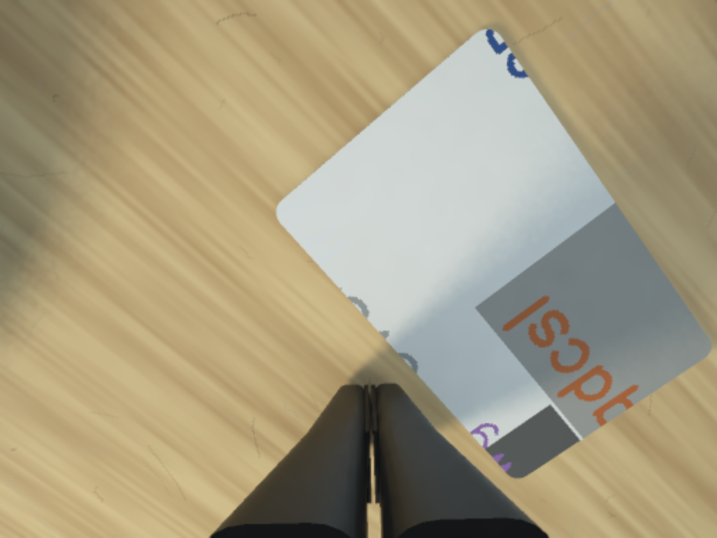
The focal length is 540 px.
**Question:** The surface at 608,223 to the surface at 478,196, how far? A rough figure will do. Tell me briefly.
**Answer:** It comes to 0.03 m.

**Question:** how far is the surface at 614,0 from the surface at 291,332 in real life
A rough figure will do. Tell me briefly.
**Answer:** Looks like 0.09 m.

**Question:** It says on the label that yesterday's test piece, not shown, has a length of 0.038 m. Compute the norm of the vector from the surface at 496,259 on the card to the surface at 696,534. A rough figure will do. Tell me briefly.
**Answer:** Looks like 0.09 m.

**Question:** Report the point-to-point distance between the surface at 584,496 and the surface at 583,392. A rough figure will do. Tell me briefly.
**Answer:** I get 0.03 m.

